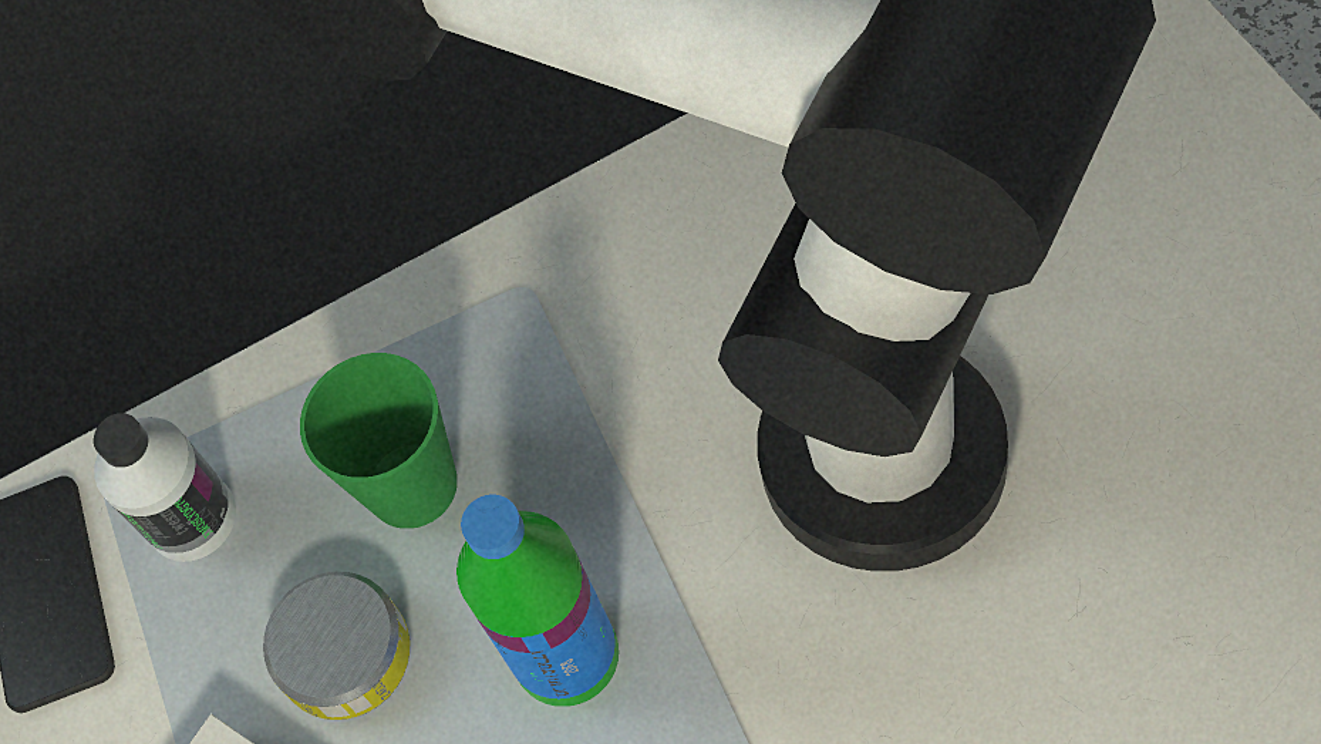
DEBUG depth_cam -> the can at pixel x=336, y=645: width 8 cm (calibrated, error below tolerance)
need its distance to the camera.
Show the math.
Physical span: about 8.0 cm (from the question)
Edges: (286, 594), (388, 696)
Apparent span = sqrt((388 - 286)^2 + (696 - 594)^2) = 144 px
Focal length: about 1870 px
Depth = focal length * physical span / apparent span = 1870 * 8.0 / 144 = 103.9 cm
